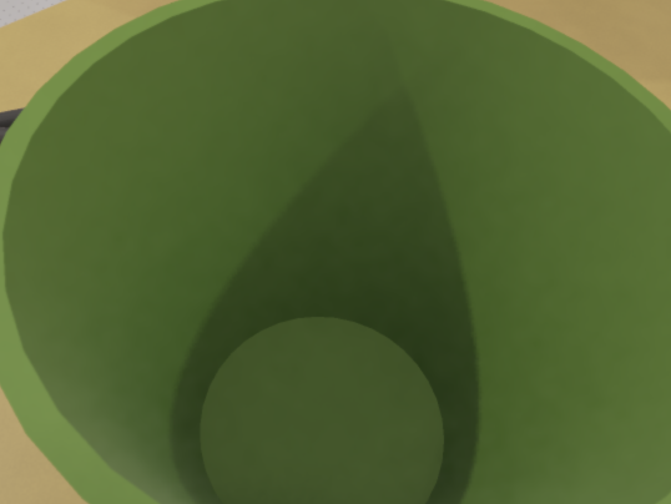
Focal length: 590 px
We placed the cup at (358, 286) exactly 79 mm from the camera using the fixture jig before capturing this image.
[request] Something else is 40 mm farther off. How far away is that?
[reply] 119 mm
